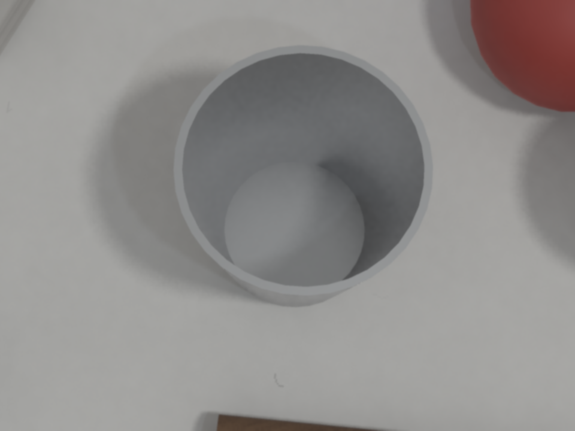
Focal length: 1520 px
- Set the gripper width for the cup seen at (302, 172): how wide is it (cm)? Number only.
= 9
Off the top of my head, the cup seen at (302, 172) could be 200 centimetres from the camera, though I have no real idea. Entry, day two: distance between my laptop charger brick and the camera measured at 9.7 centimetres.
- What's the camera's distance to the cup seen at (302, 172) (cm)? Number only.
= 62.7
